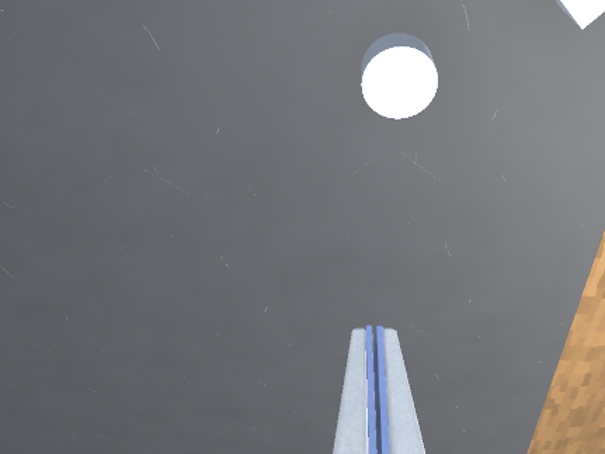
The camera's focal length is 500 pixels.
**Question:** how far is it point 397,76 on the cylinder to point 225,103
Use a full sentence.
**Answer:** Taking depth into account, point 397,76 on the cylinder and point 225,103 are 13.3 centimetres apart.

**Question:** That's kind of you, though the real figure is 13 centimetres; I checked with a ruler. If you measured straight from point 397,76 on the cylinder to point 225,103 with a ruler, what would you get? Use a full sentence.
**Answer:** Measured in 3D, the distance from point 397,76 on the cylinder to point 225,103 is 13 centimetres.

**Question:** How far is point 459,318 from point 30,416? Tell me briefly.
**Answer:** Straight-line distance, point 459,318 to point 30,416: 56.9 centimetres.

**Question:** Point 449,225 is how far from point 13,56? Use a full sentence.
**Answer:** A string stretched from point 13,56 to point 449,225 would measure 35.5 centimetres.

